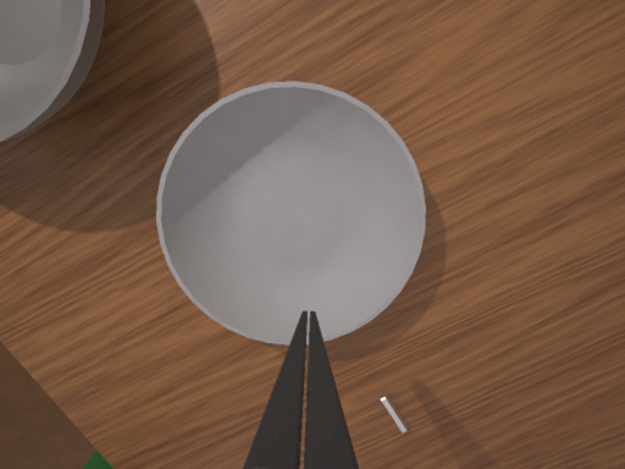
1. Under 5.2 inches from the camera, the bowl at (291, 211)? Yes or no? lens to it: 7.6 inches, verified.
no
